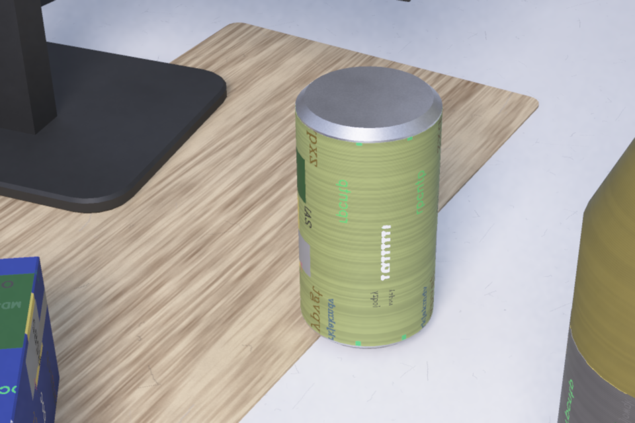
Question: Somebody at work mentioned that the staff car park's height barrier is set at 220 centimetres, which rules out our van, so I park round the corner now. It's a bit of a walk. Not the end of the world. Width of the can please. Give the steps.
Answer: Depth ~ 57.9 cm
Edges: (297, 207), (437, 207)
Span in pixels = 437 - 297 = 140 px
Focal length ~ 1260 px
Actual span = depth * span in pixels / focal length = 57.9 * 140 / 1260 = 6.4 cm
